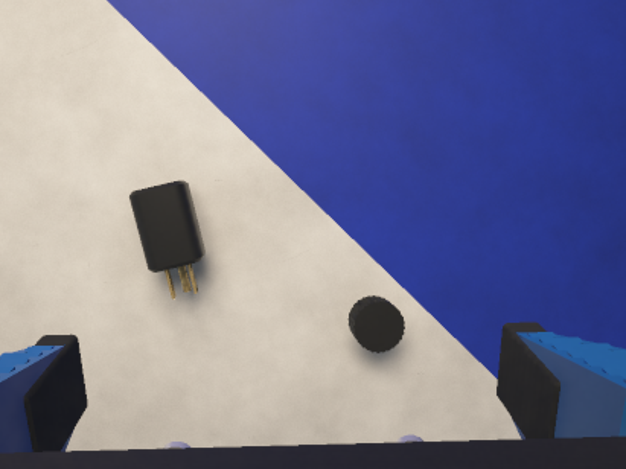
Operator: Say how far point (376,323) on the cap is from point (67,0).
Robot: The 3D distance between point (376,323) on the cap and point (67,0) comes to 25 cm.
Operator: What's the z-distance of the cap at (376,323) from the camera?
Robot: The distance between the lens and the cap at (376,323) is 30 cm.
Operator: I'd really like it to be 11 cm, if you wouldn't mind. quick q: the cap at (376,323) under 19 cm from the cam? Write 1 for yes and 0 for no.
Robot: 0
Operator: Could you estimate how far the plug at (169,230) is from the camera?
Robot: Measured from the camera, the plug at (169,230) is 27 cm away.
